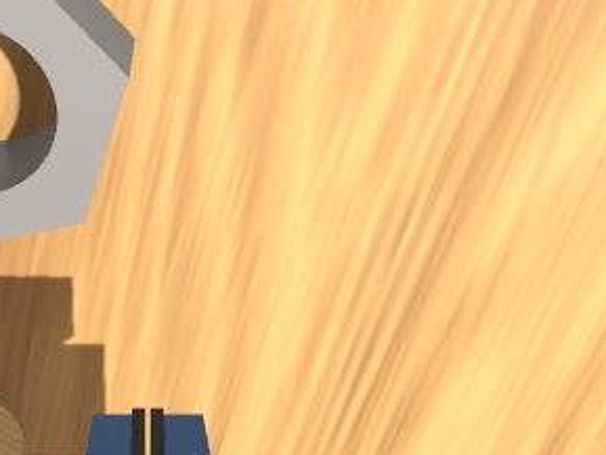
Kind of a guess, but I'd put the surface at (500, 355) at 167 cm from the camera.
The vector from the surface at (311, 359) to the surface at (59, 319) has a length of 5 cm.
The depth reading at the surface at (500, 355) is 16 cm.
